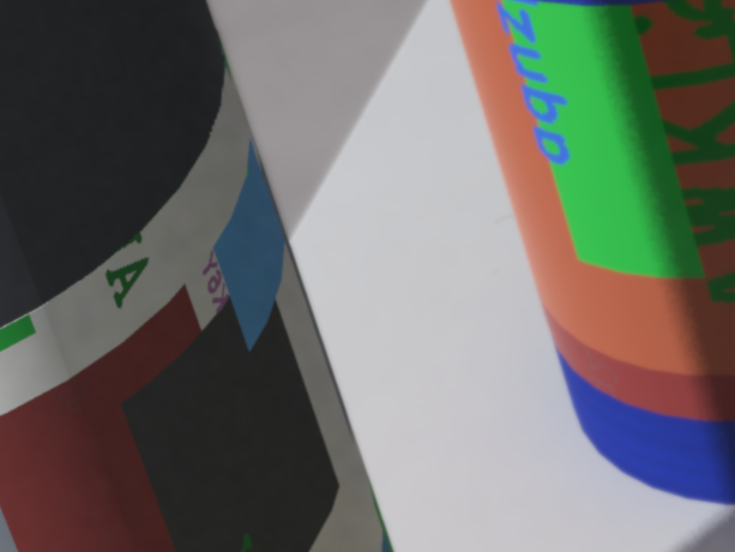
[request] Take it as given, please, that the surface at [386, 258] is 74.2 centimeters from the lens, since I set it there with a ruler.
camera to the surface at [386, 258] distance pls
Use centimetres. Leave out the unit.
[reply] 74.2
